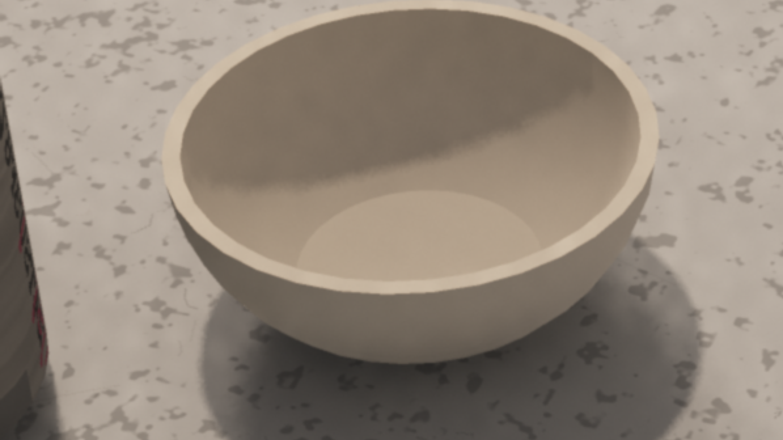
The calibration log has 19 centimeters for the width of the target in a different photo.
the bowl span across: 8 centimeters
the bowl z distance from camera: 46 centimeters
